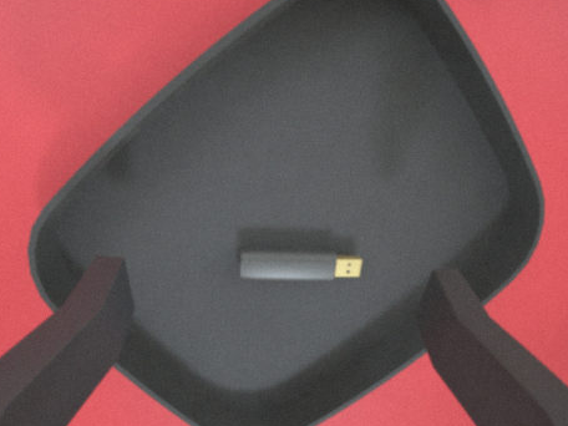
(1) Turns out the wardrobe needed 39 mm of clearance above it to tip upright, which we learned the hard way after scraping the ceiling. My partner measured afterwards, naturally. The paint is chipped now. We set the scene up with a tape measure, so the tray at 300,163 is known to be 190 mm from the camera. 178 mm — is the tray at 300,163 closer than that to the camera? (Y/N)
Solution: N
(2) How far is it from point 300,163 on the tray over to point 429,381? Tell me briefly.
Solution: 189 mm
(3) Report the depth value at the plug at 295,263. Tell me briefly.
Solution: That's 191 mm.
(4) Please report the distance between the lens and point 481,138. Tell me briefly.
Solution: It's 198 mm away.
